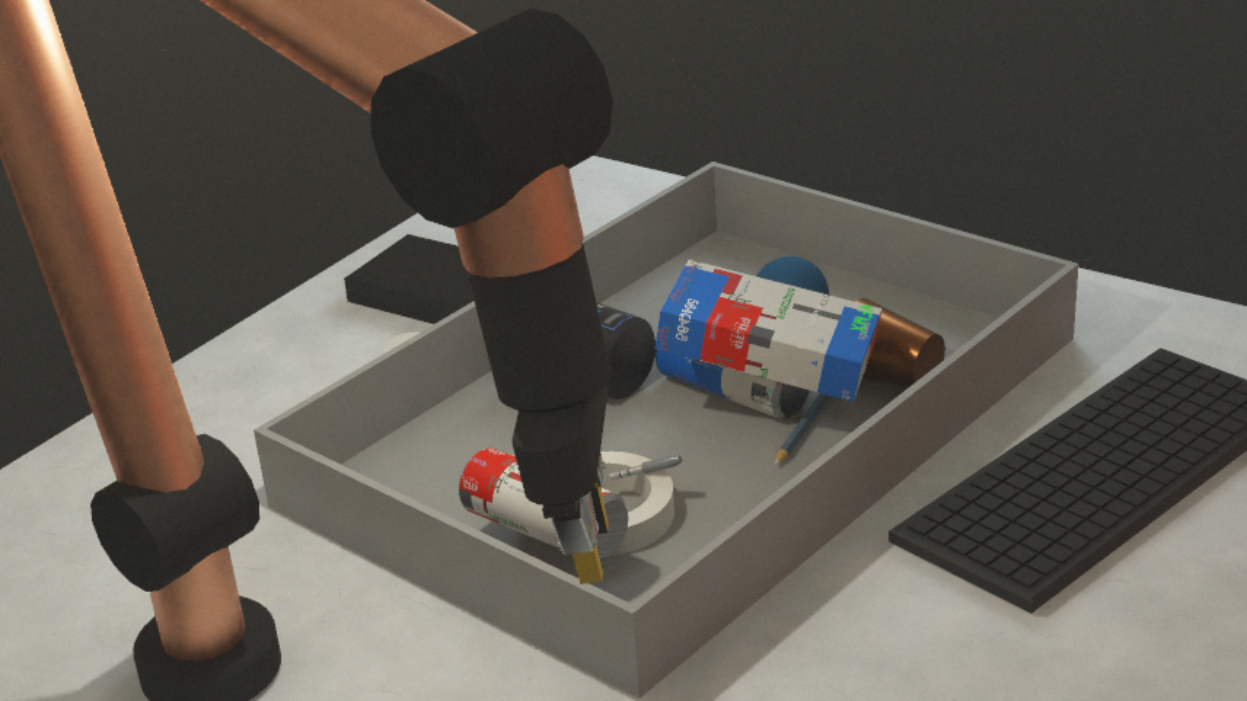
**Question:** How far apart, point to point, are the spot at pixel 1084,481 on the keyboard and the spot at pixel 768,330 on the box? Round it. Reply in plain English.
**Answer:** In the real scene, the spot at pixel 1084,481 on the keyboard and the spot at pixel 768,330 on the box are separated by 1 ft, point to point.

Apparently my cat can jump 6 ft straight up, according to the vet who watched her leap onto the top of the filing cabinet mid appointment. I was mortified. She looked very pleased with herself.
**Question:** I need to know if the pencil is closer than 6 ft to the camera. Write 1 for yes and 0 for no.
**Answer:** 1

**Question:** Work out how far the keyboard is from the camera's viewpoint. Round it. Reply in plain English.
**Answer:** The depth of the keyboard is 5 ft.

